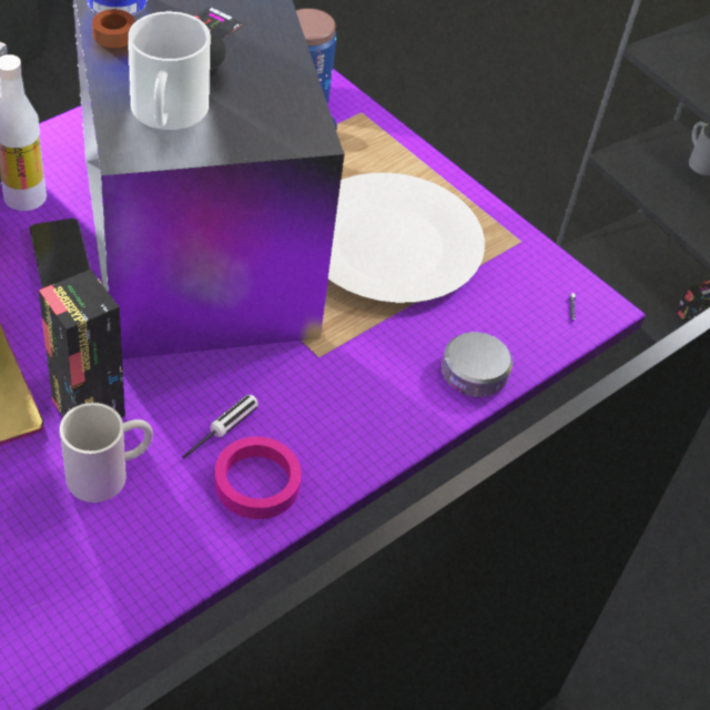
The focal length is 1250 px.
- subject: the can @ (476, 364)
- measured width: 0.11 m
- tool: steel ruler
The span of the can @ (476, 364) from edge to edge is 0.11 m.
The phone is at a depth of 2.27 m.
